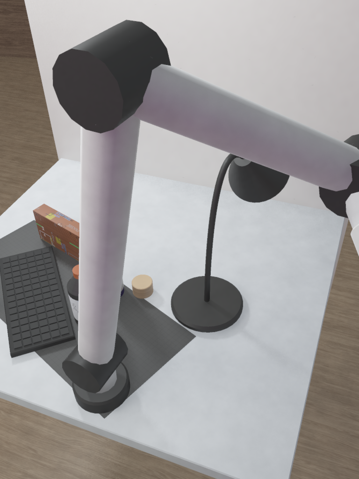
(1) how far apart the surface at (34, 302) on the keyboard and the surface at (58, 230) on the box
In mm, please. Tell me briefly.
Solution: Just about 190 mm.
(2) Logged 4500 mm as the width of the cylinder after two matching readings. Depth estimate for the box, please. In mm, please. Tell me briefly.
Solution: Estimated at 1184 mm.
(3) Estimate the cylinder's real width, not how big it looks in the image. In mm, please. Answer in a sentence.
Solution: I think there's been a mix-up: it looks like 44 mm, not 4500 mm.
